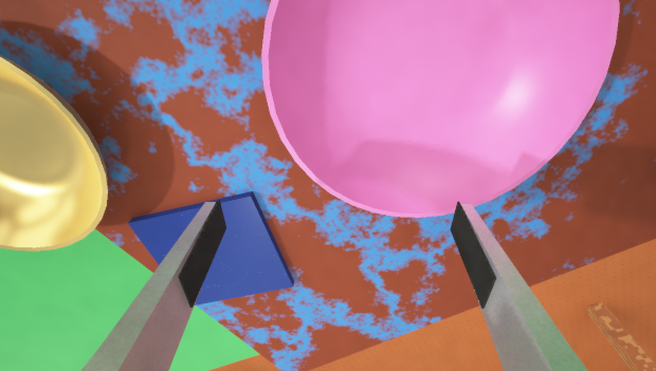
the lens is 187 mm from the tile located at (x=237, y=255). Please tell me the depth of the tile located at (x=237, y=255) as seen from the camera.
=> 187 mm
